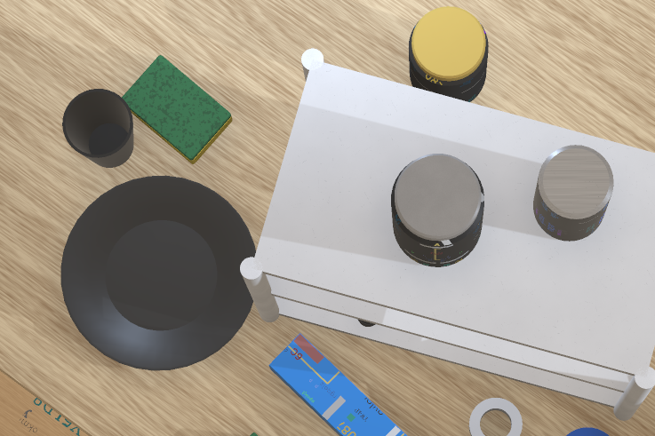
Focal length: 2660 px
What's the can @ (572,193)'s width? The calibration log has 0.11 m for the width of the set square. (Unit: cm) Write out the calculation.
Depth ~ 231.6 cm
Edge pixels: (537, 184), (608, 201)
Size in pixels = sqrt((608 - 537)**2 + (201 - 184)**2) = 73 px
True size = depth * size in pixels / focal length = 231.6 * 73 / 2660 = 6.4 cm
